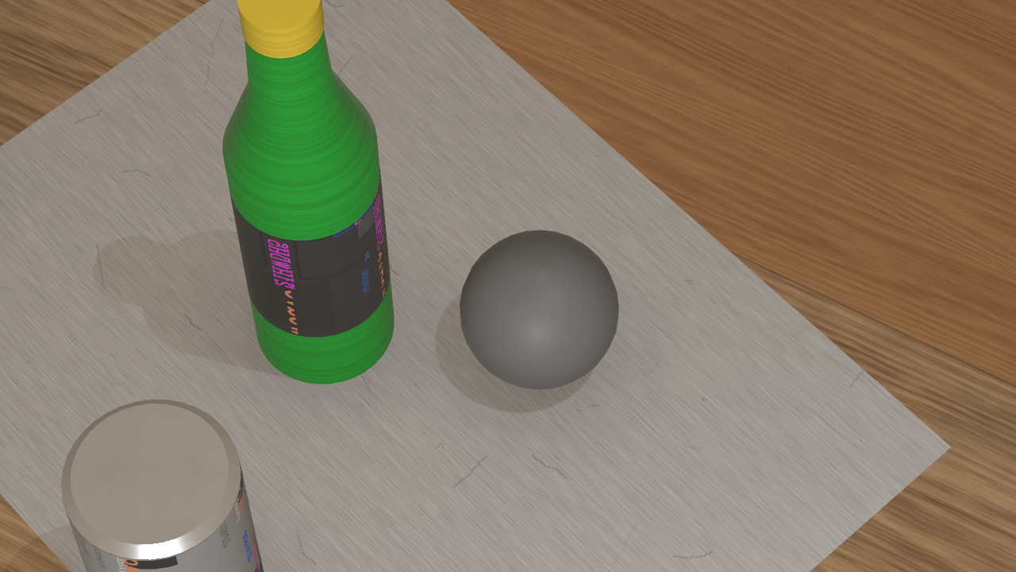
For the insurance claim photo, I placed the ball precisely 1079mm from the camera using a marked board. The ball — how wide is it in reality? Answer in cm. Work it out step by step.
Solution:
Distance from the camera ≈ 107.9 cm (your figure)
Opposite edges: (468, 345), (610, 274)
Size in the image = √((610 − 468)² + (345 − 274)²) = 159 px
Focal length ≈ 2610 px
Real size = distance from the camera × size in the image / focal length = 107.9 × 159 / 2610 = 6.6 cm
